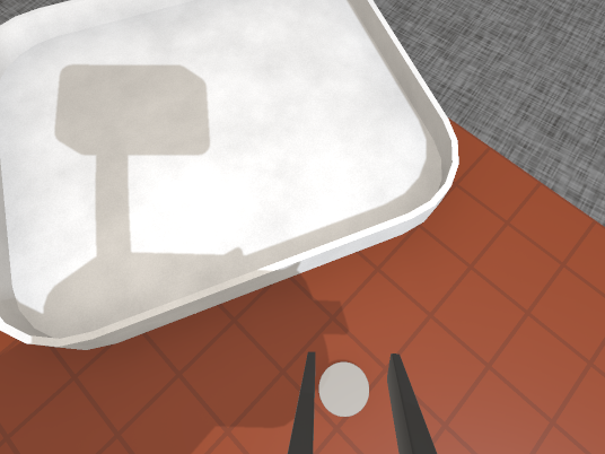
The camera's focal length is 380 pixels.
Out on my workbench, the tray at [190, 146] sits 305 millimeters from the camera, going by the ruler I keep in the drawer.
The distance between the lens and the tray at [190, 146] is 305 millimeters.
